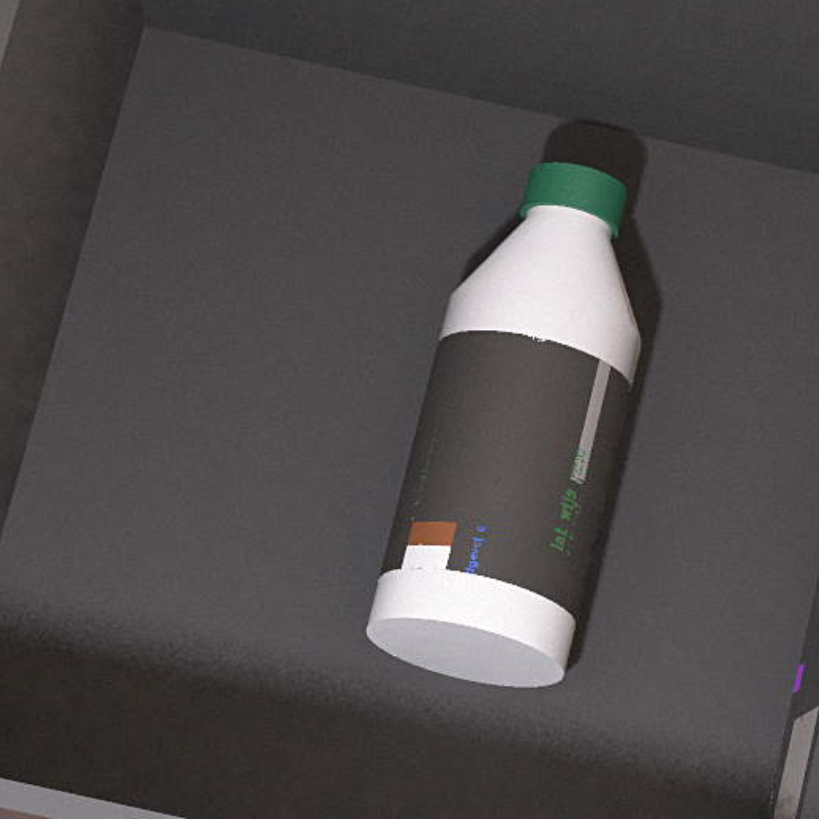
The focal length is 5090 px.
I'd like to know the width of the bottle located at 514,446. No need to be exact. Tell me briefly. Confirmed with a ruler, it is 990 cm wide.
It looks closer to 6 cm, so I'd double-check that 990 cm.

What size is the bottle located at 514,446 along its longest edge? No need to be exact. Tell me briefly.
close to 15 cm

